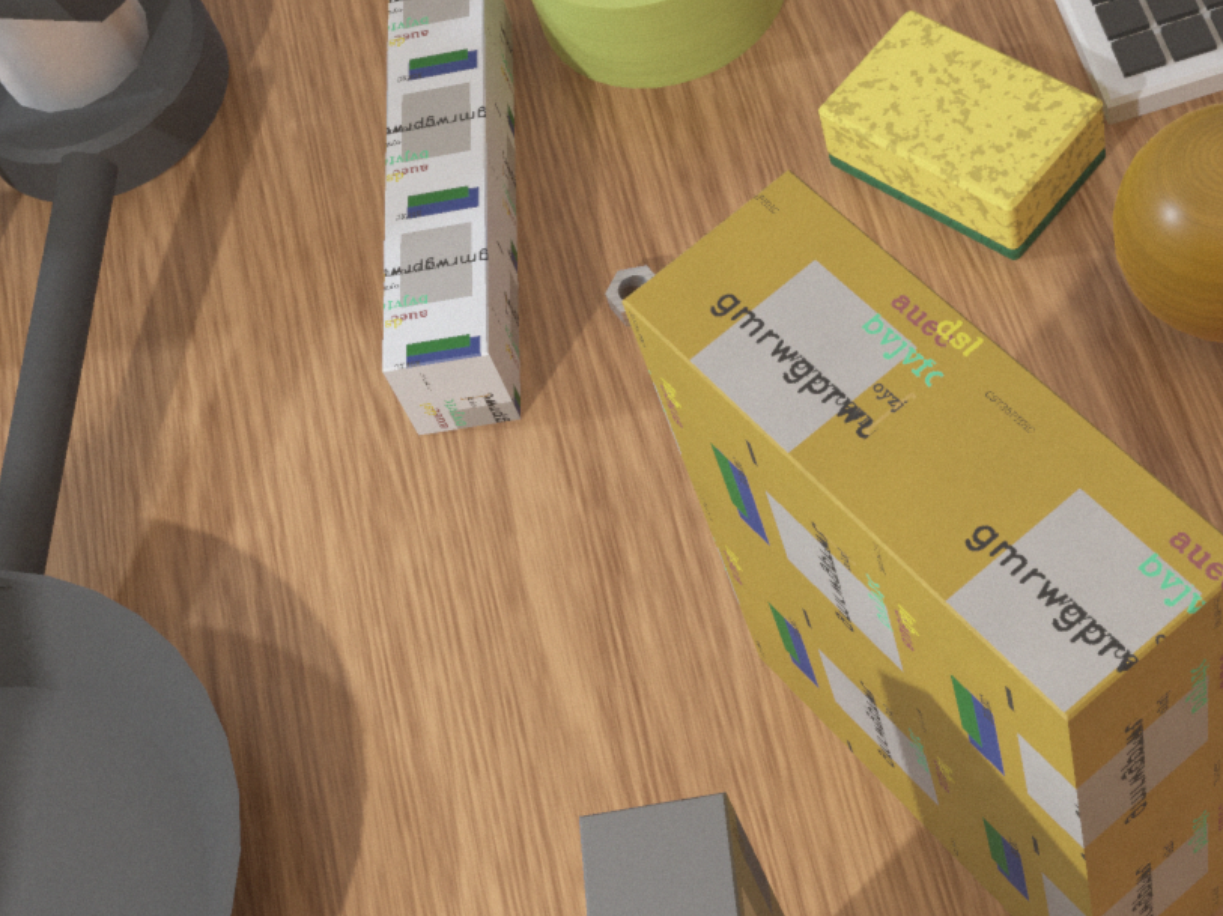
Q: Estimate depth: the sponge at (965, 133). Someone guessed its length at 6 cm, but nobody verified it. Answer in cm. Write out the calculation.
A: Physical size ≈ 9.4 cm
Edge pixels: (852, 72), (1076, 190)
Apparent size = √((1076 - 852)² + (190 - 72)²) = 253 px
Focal length ≈ 2260 px
Distance = focal length · physical size / apparent size = 2260 · 9.4 / 253 = 84.0 cm
